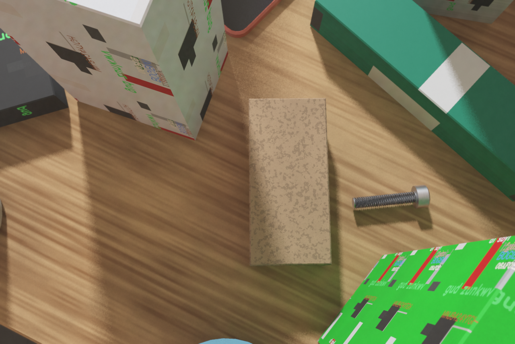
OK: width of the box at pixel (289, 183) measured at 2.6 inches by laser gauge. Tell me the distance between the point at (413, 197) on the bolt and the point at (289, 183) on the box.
4.6 inches
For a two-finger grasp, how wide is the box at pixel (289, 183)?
2.6 inches
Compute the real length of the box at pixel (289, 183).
5.6 inches
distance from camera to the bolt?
18.1 inches
